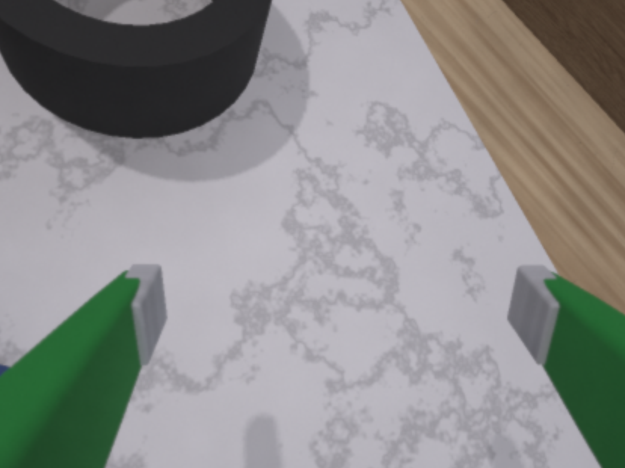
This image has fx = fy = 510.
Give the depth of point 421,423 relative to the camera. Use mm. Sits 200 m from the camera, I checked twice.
200 m can't be right. It looks like about 200 mm.
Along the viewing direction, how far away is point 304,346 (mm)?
Around 197 mm.
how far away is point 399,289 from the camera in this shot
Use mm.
Around 215 mm.
